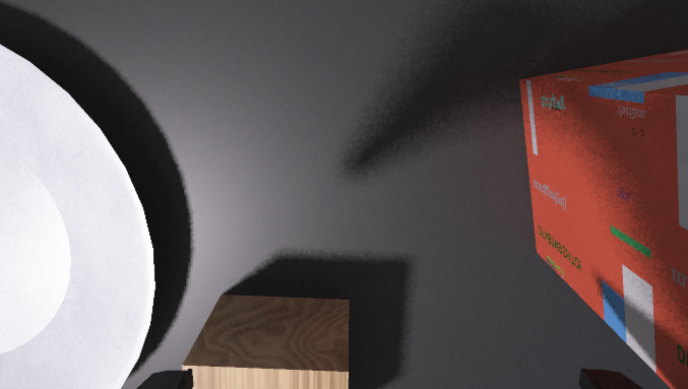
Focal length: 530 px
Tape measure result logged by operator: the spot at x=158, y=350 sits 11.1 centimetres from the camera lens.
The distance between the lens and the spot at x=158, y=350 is 11.1 centimetres.
